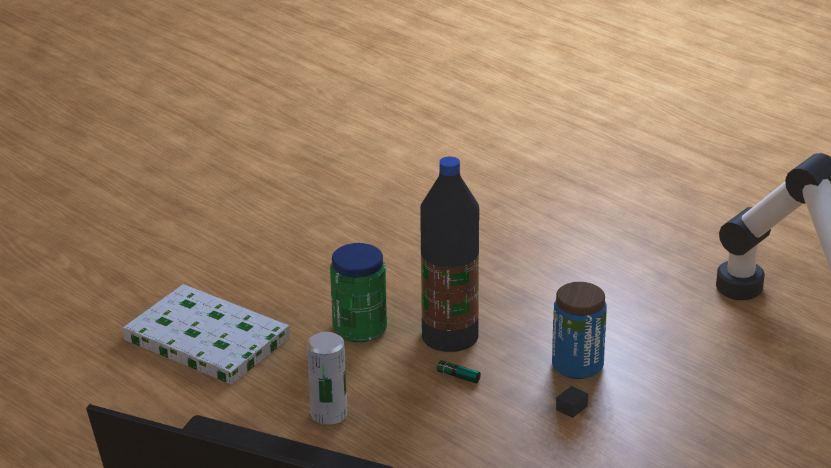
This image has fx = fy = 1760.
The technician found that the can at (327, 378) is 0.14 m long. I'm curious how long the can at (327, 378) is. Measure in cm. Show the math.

Physical size = 14.0 cm (as stated)
No estimate is needed, so the answer is 14.0 cm.
